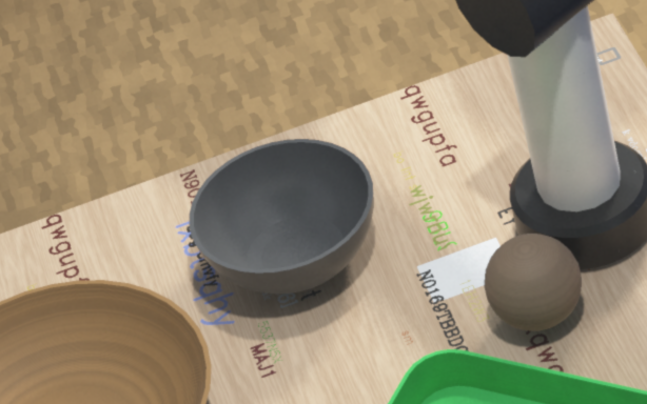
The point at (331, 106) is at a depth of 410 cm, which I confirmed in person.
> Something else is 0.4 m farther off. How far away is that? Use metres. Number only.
4.5
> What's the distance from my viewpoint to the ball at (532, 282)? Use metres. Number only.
2.16
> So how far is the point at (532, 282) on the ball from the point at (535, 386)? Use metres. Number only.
0.08
